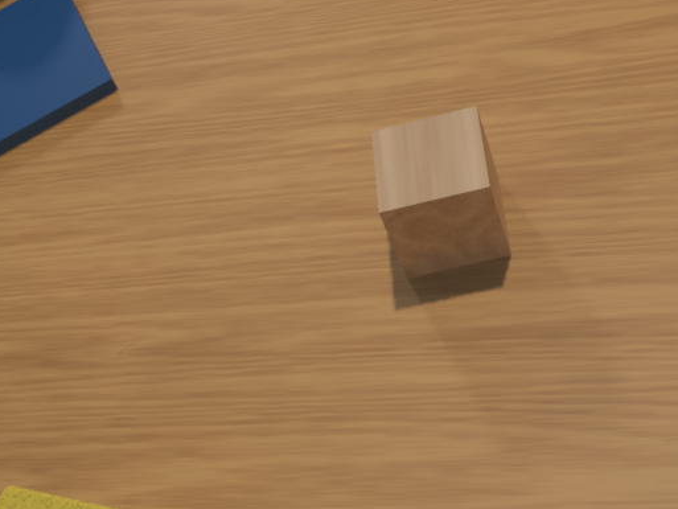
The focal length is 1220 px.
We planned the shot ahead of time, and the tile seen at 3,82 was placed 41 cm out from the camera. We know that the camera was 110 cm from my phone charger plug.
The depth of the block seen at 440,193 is 29.2 cm.
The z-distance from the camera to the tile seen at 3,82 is 41 cm.
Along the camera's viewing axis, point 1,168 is 39.1 cm out.
